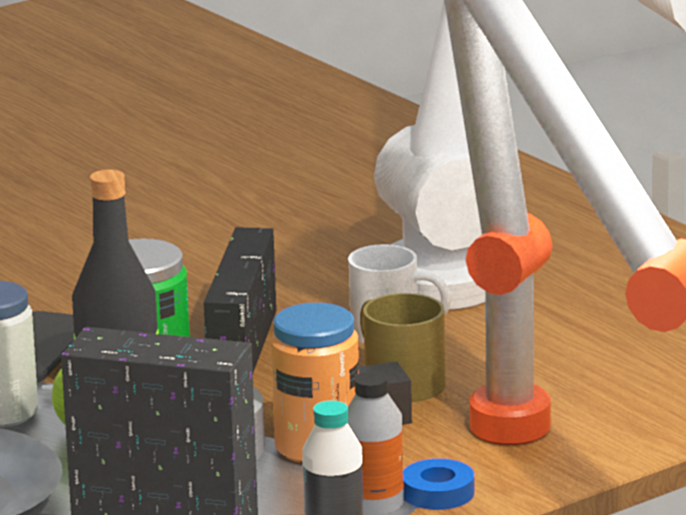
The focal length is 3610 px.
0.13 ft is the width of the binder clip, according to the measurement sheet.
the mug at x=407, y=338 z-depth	11.3 ft
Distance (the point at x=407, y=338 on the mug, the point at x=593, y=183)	1.4 ft
